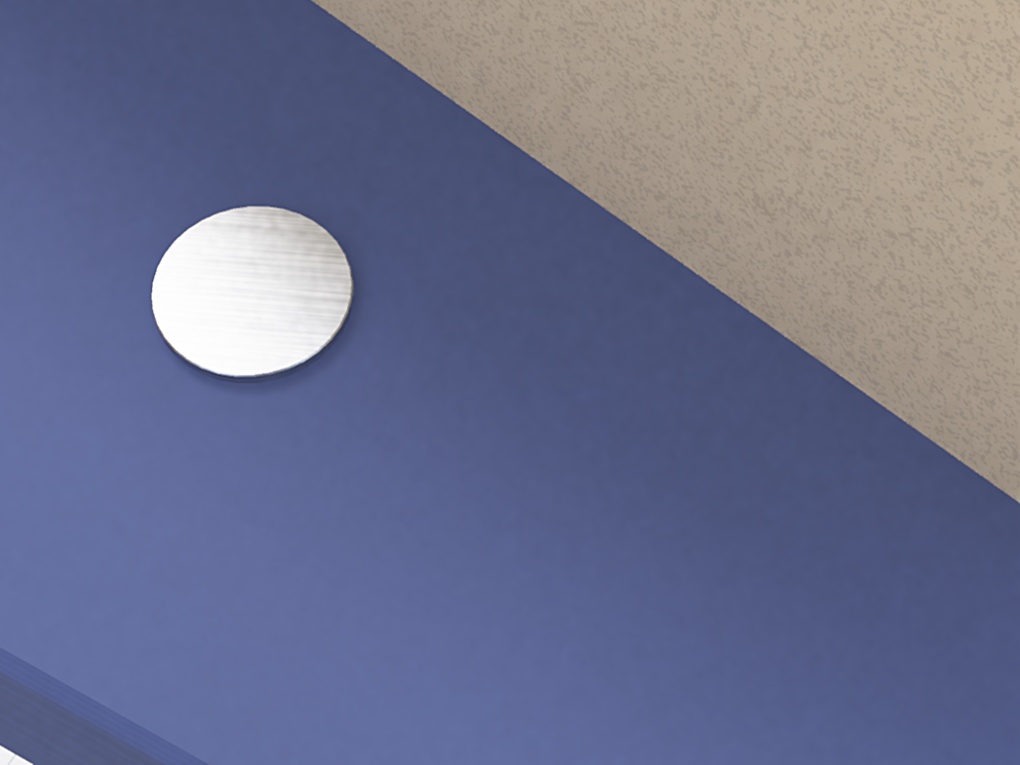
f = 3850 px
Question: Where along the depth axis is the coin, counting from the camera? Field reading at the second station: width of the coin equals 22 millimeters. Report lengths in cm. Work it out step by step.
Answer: True size = 2.2 cm (from the question)
Opposite edges: (152, 309), (351, 280)
Size in pixels = √((351 - 152)² + (309 - 280)²) = 201 px
Distance = focal length · true size / size in pixels = 3850 · 2.2 / 201 = 42.1 cm
